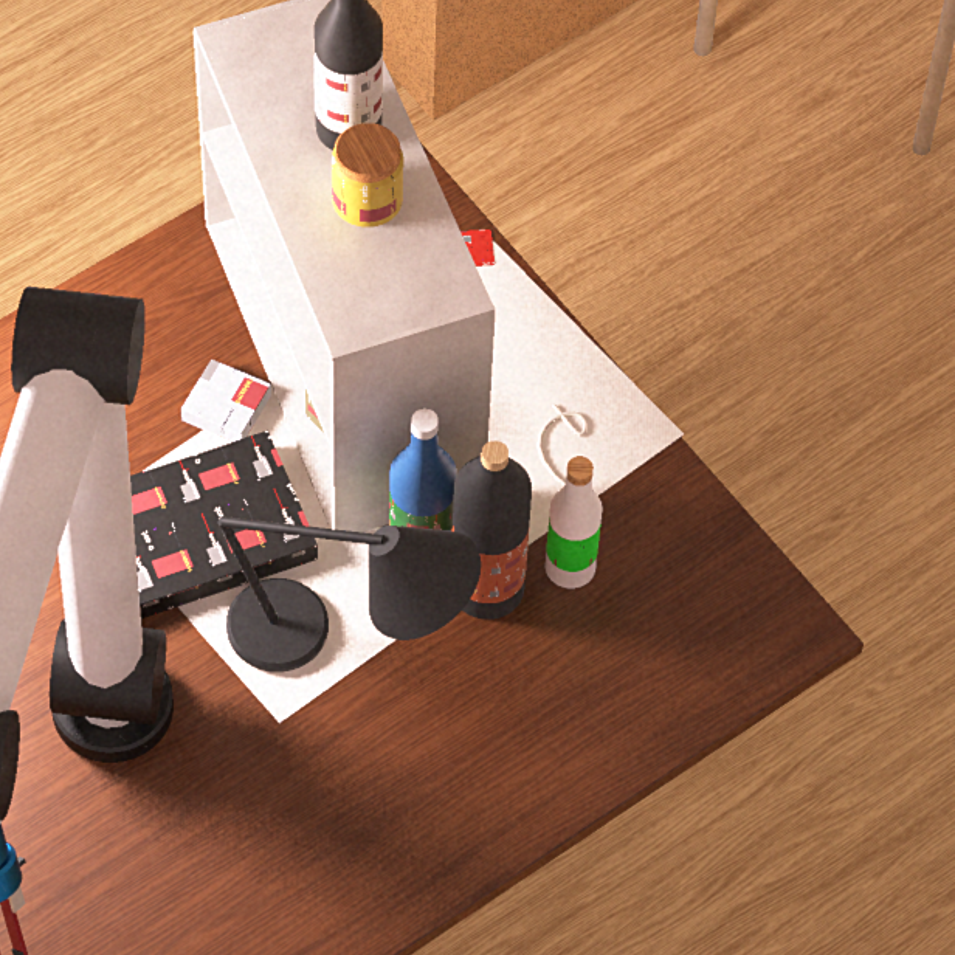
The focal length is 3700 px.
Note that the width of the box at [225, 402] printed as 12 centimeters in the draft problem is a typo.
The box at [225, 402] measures 9 centimeters across.
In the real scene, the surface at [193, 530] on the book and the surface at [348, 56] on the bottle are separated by 65 centimeters, point to point.
